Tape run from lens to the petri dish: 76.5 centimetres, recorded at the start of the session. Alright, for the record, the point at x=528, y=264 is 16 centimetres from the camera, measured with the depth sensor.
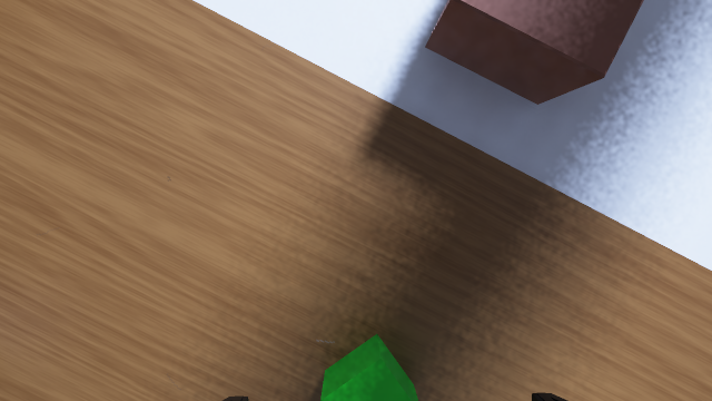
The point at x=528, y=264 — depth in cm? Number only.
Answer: 16
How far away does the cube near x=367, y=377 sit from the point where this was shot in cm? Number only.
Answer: 13.9
